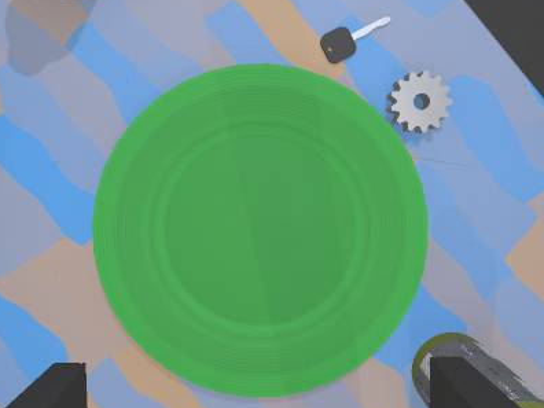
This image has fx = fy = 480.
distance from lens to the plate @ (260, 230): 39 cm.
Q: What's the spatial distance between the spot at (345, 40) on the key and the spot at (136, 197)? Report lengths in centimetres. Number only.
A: 20.8
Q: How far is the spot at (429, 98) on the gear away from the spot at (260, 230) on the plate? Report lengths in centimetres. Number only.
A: 16.8
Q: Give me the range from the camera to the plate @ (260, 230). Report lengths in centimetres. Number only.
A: 39
